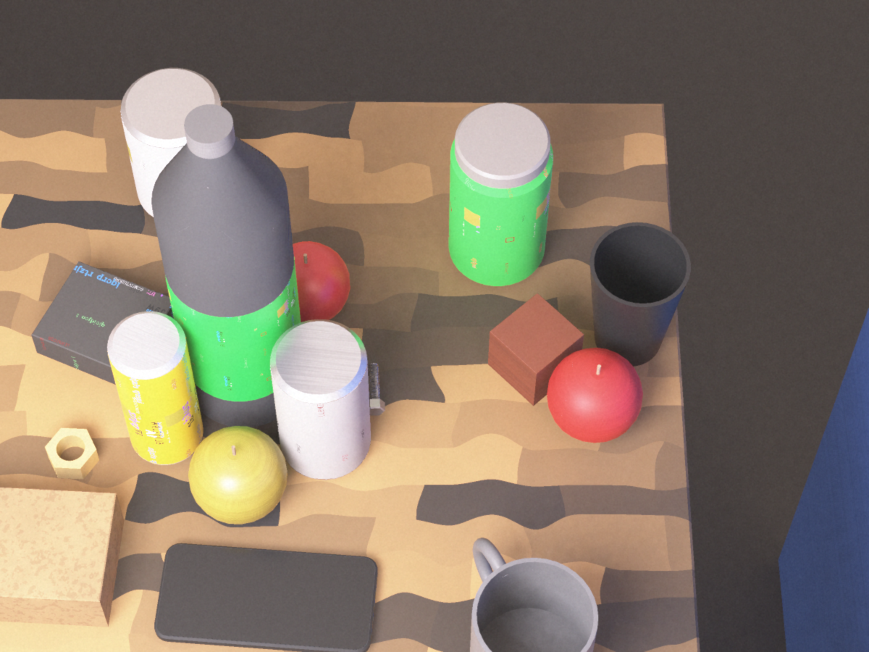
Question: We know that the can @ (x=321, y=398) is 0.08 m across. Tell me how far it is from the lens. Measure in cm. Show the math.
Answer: True span = 8.0 cm (as stated)
Edges: (275, 401), (369, 397)
Apparent span = √((369 − 275)² + (401 − 397)²) = 94 px
Focal length ≈ 2030 px
Depth = focal length × true span / apparent span = 2030 × 8.0 / 94 = 172.8 cm
